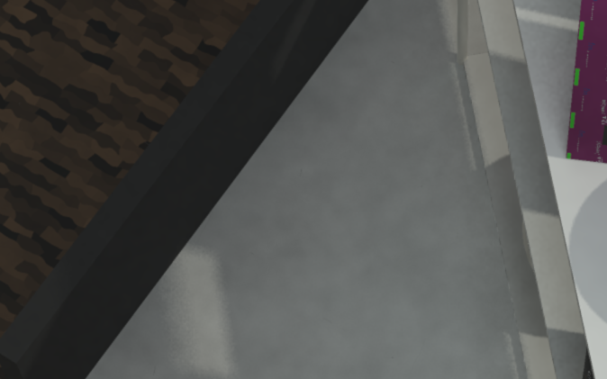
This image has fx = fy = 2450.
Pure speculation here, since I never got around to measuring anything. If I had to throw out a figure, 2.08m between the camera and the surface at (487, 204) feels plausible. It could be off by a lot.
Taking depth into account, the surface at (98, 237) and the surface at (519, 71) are 0.31m apart.
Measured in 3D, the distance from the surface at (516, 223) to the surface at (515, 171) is 0.19m.
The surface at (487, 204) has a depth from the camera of 1.82m.
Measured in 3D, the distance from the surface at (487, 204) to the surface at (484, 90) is 0.09m.
